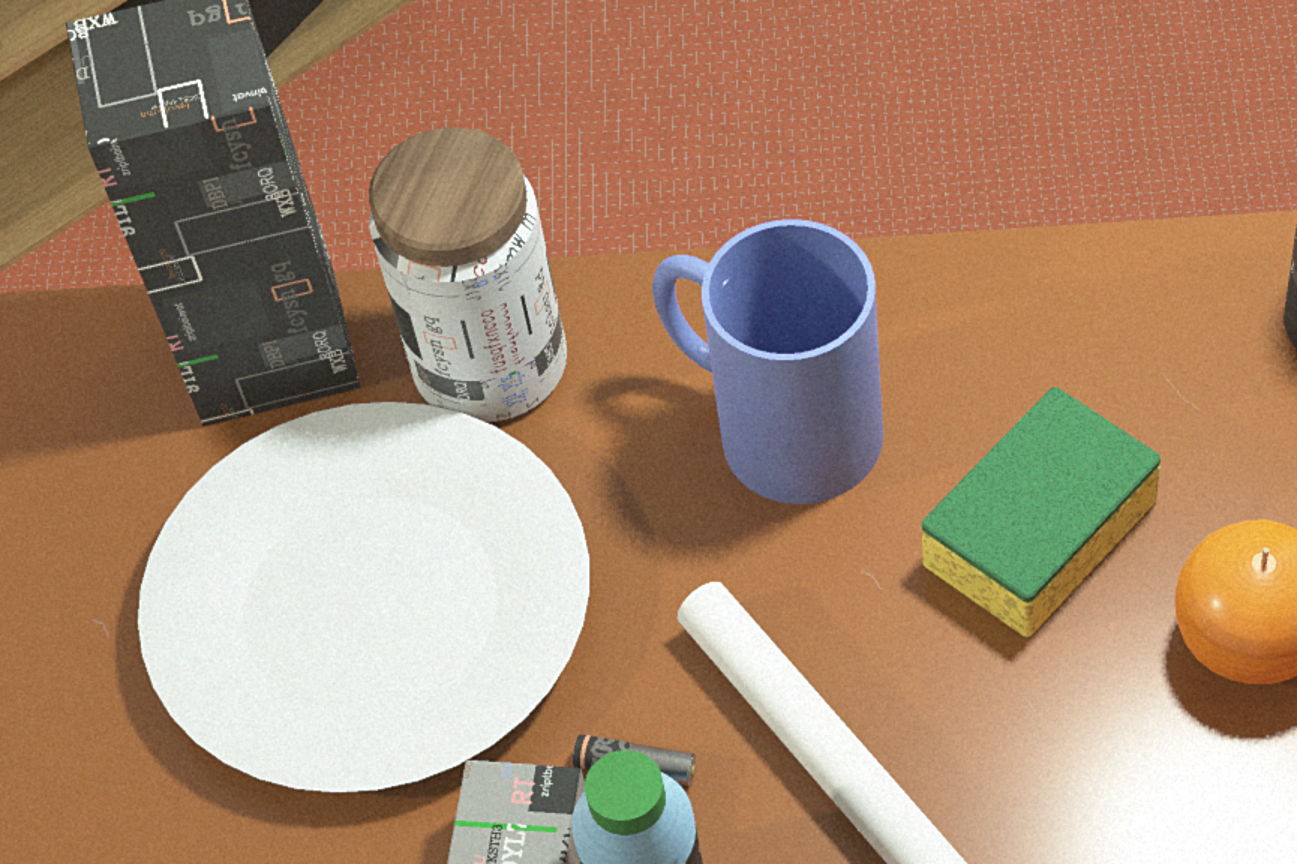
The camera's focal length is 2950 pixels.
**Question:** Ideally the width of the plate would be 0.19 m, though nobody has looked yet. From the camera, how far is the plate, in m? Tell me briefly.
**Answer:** It's about 1.29 m away.

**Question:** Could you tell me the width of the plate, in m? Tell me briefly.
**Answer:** 0.2 m wide.

